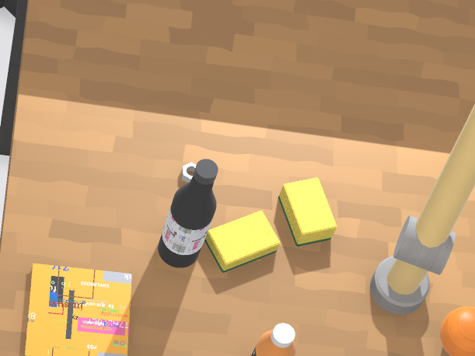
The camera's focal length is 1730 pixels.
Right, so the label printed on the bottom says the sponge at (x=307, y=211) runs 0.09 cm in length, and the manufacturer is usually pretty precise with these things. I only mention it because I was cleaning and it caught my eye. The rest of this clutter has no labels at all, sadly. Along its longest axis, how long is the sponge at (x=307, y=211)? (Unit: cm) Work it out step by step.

0.09 cm can't be right, so I'll go by the picture.
Distance ≈ 253.1 cm
Opposite edges: (296, 182), (318, 241)
Apparent size = √((318 − 296)² + (241 − 182)²) = 63 px
Physical size = distance × apparent size ÷ focal length = 253.1 × 63 ÷ 1730 = 9.2 cm
